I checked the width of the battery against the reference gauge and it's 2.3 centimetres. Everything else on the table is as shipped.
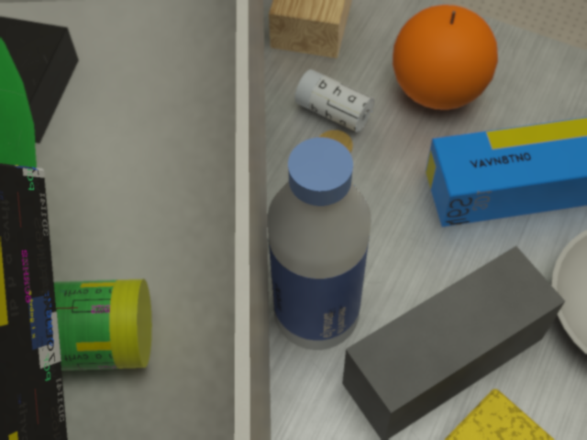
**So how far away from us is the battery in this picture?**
53.5 centimetres.

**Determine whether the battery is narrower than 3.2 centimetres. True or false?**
True

